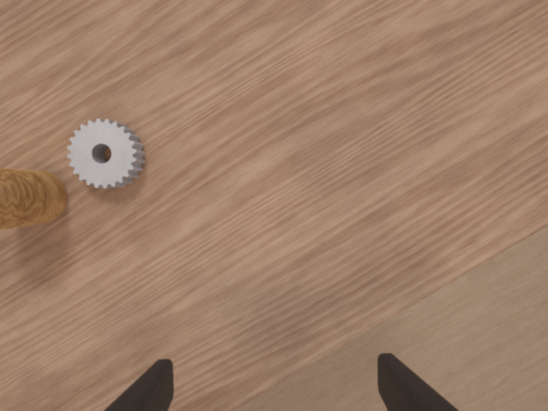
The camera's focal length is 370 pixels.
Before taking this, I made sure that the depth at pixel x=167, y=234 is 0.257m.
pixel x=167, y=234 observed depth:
0.257m
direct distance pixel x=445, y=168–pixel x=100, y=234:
0.24m
